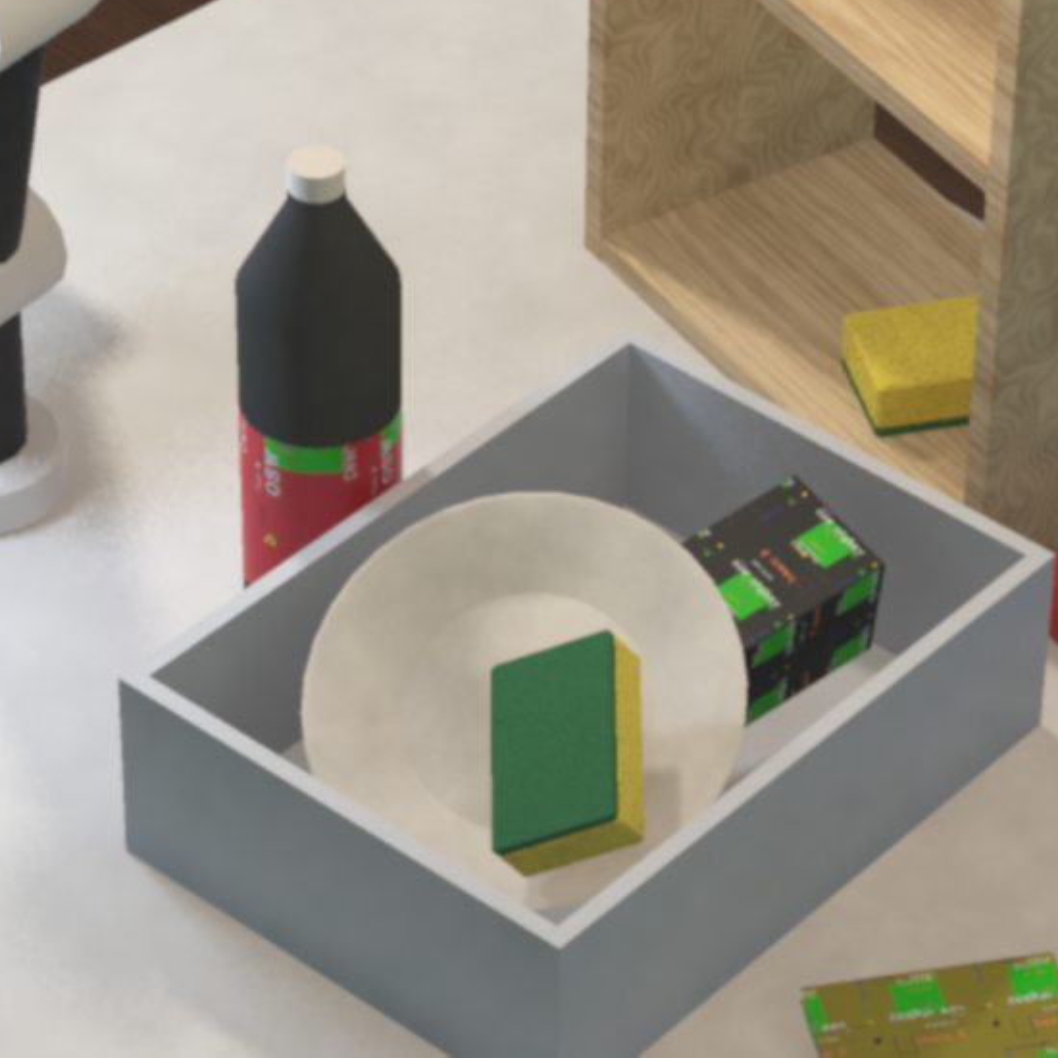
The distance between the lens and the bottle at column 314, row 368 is 283 cm.
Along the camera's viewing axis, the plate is 281 cm out.
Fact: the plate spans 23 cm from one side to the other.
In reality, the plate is 23 cm wide.
